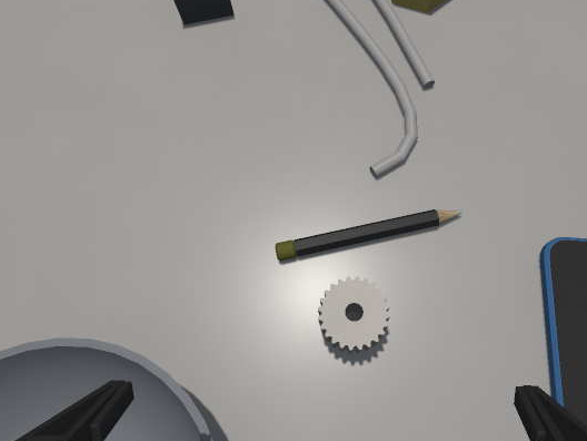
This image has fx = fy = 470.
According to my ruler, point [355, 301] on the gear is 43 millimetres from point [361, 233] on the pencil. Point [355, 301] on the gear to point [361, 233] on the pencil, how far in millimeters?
43 millimetres
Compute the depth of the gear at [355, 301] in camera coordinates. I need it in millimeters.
219 millimetres
